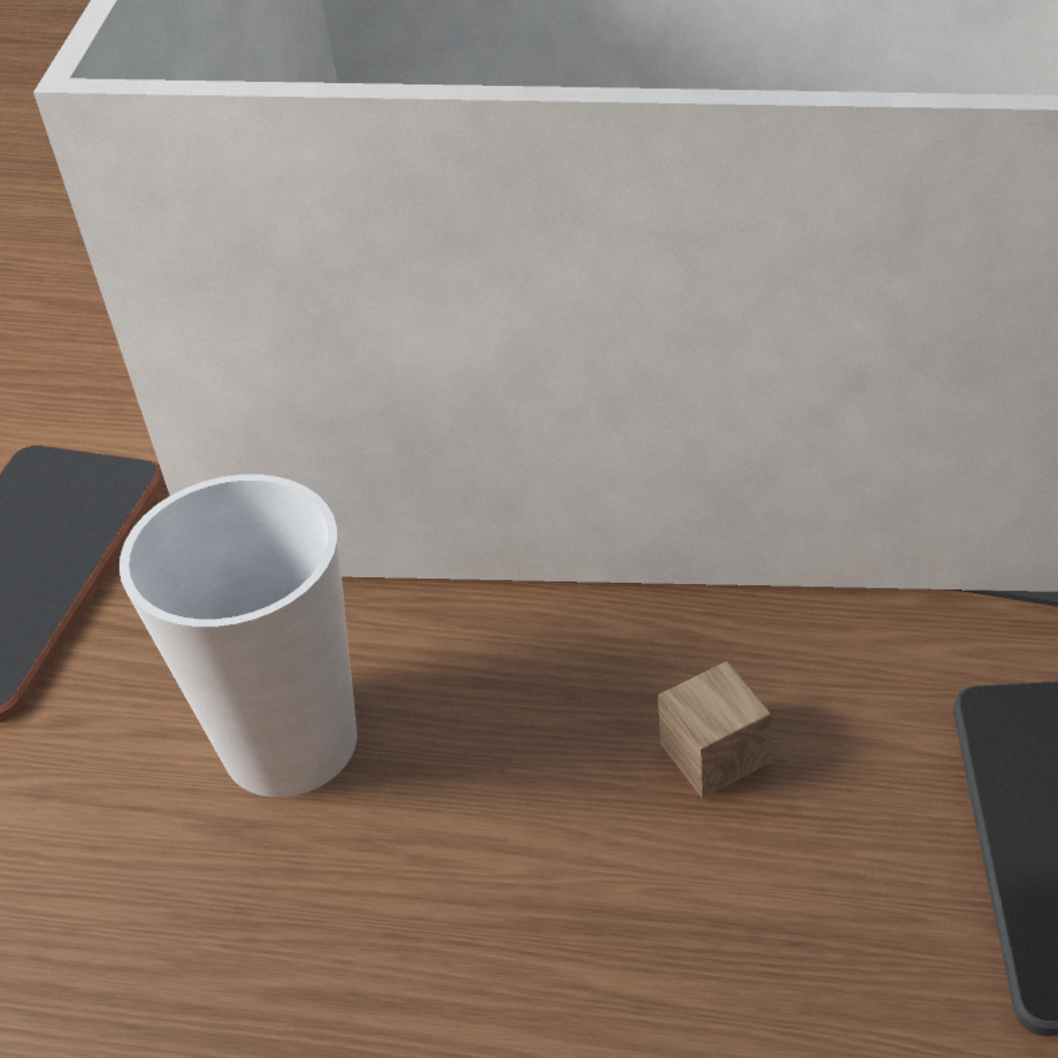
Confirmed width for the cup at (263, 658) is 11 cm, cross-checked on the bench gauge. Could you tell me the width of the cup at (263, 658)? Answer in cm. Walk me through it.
Real size = 11.0 cm (given)
Answer: 11.0 cm
